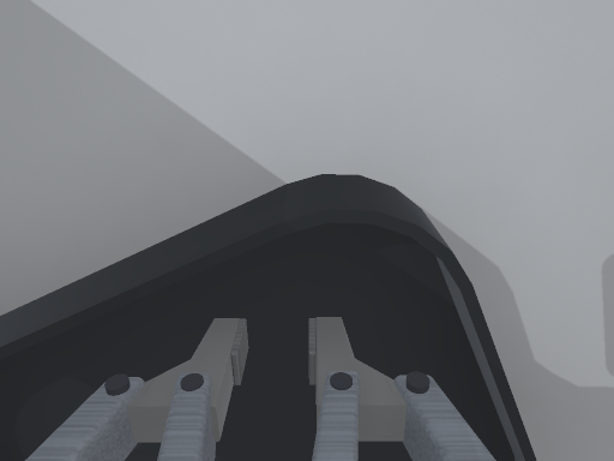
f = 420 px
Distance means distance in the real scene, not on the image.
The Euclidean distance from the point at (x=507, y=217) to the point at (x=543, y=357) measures 6 centimetres.
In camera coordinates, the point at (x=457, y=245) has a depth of 13 centimetres.
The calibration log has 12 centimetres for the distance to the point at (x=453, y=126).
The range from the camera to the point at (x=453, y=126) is 12 centimetres.
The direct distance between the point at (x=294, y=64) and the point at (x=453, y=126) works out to 5 centimetres.
